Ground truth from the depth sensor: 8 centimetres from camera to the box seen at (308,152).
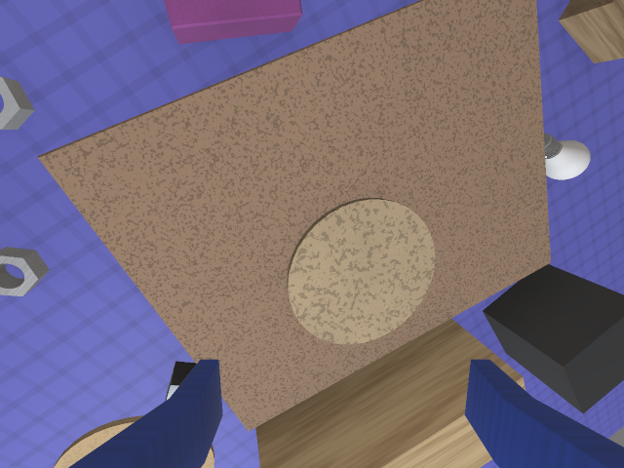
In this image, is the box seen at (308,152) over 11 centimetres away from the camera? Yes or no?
no
